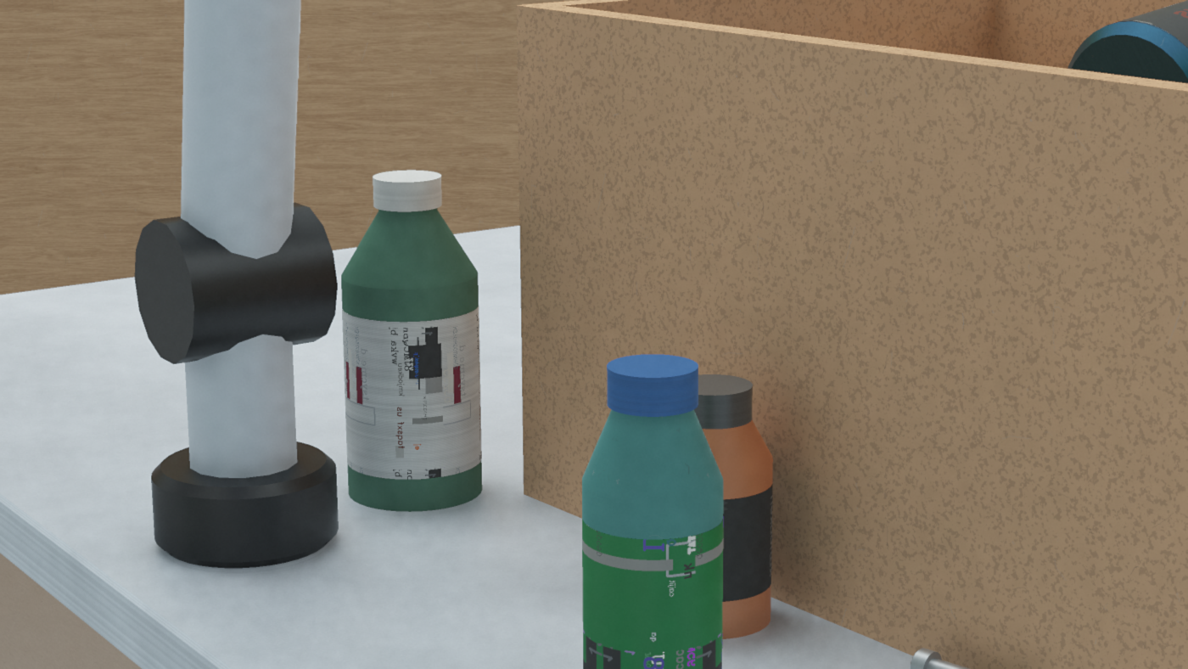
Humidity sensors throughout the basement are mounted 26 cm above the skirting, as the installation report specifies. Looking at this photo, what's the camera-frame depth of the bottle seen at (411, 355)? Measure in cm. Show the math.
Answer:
True span ≈ 6.0 cm
Opposite edges: (343, 342), (479, 339)
Span in the image = √((479 - 343)² + (342 - 339)²) = 136 px
Focal length ≈ 2220 px
Distance from the camera = focal length · true span / span in the image = 2220 · 6.0 / 136 = 97.9 cm
